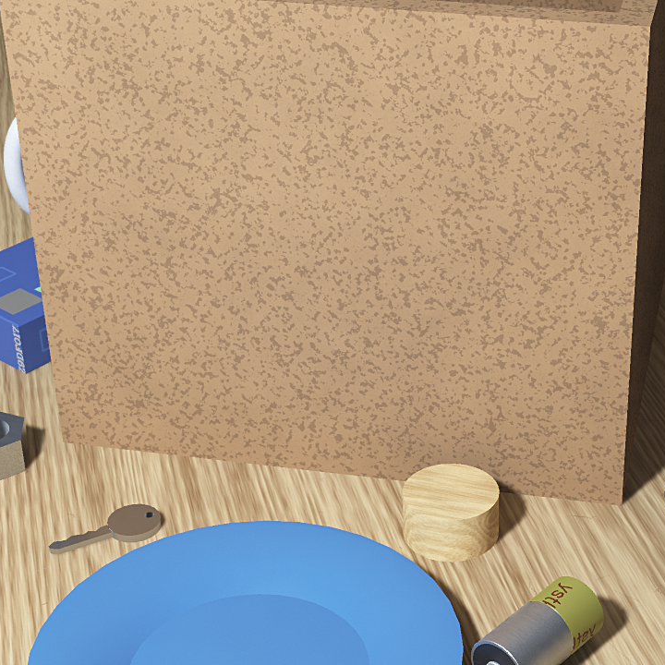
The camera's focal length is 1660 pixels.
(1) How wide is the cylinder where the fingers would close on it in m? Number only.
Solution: 0.04
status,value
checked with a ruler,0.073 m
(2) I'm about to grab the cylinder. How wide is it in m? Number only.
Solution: 0.073
